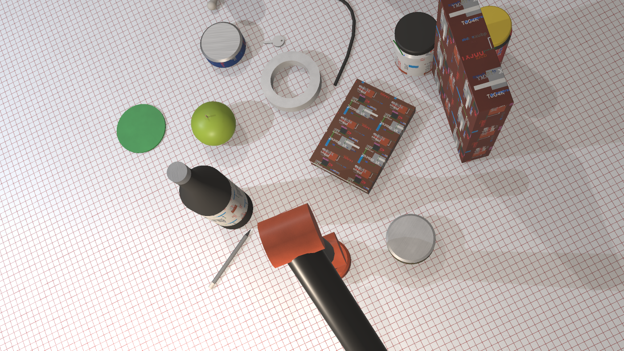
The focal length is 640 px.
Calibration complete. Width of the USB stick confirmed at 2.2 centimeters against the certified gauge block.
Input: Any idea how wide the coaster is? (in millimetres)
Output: The coaster: about 99 mm.
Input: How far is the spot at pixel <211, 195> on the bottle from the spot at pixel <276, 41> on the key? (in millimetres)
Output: Roughly 406 mm in a straight line.
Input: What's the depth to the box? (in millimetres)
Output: Around 885 mm.
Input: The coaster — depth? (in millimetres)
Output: Estimated at 1250 mm.
